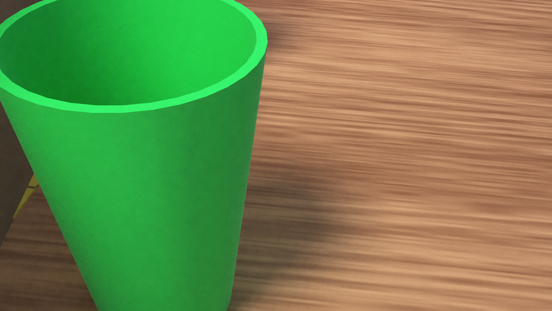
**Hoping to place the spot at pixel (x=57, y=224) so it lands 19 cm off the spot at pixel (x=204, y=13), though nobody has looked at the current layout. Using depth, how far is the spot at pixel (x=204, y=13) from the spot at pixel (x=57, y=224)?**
12.7 cm

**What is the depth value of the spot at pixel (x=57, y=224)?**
24.5 cm

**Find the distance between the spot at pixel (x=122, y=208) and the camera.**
14.4 cm

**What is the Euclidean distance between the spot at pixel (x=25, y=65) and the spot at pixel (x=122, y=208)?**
5.4 cm

